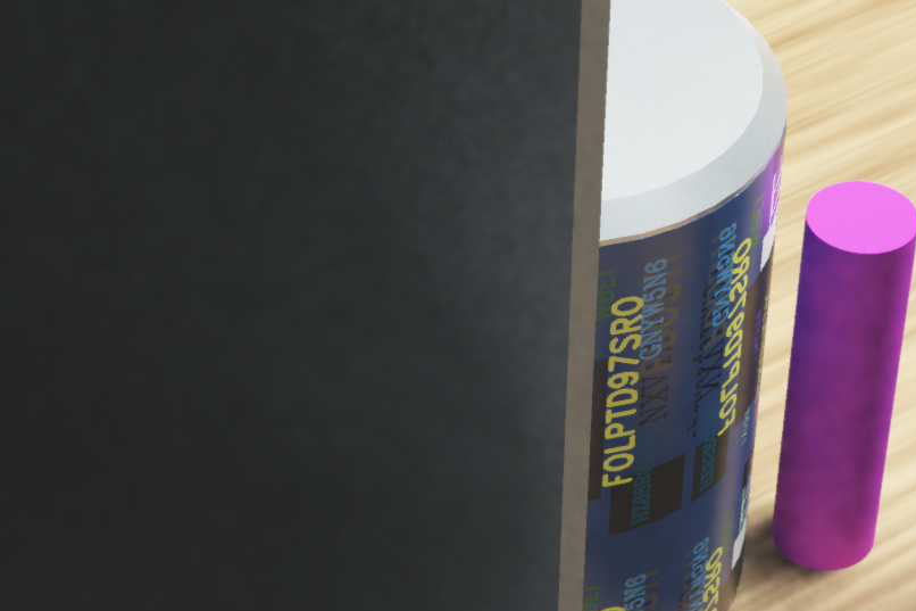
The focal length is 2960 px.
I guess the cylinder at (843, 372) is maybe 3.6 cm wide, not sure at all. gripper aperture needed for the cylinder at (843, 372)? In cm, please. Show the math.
Distance: about 50.3 cm
Edge pixels: (788, 369), (895, 382)
Size in the image = sqrt((895 - 788)^2 + (382 - 369)^2) = 108 px
True size = distance * size in the image / focal length = 50.3 * 108 / 2960 = 1.8 cm
